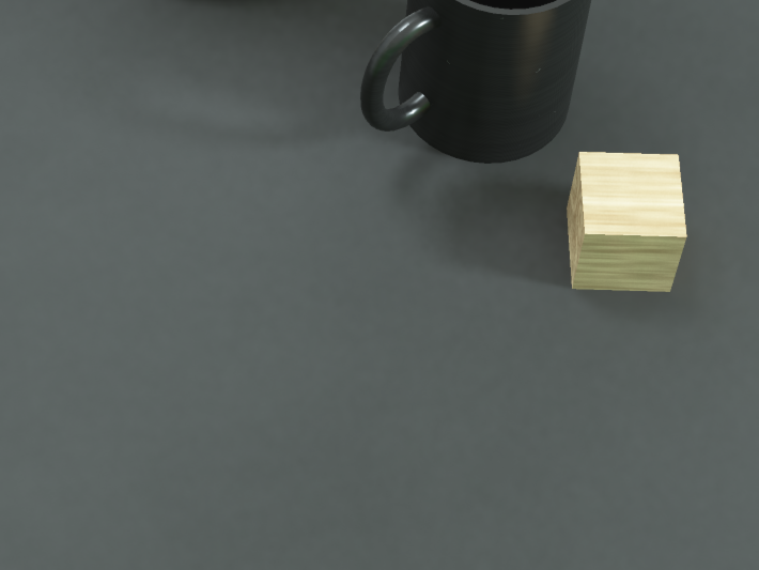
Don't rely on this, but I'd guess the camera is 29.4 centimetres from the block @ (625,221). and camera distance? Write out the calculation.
Real size ≈ 5.1 cm
Edges: (567, 220), (684, 223)
Size in the image = √((684 - 567)² + (223 - 220)²) = 117 px
Focal length ≈ 2210 px
Distance = focal length × real size / size in the image = 2210 × 5.1 / 117 = 96.3 cm
